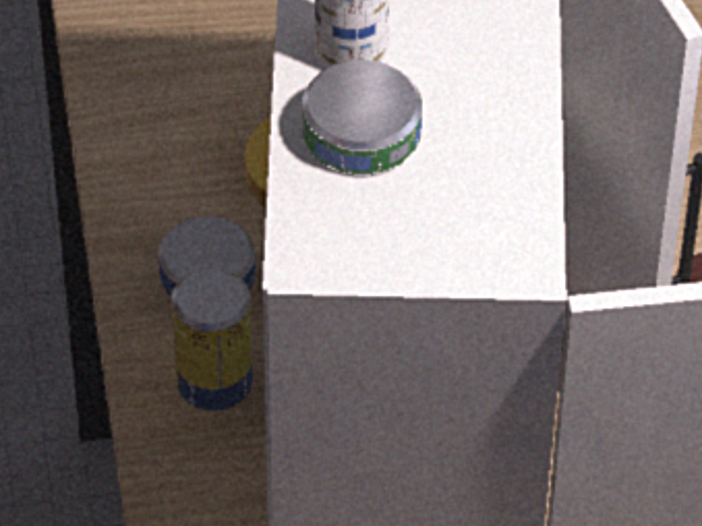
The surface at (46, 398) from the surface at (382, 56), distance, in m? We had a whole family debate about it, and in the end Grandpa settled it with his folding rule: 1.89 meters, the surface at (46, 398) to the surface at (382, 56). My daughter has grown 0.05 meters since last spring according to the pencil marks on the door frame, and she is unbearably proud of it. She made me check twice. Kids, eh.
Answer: 1.89 meters
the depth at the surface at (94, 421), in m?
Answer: 4.58 meters
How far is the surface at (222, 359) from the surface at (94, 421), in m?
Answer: 1.27 meters
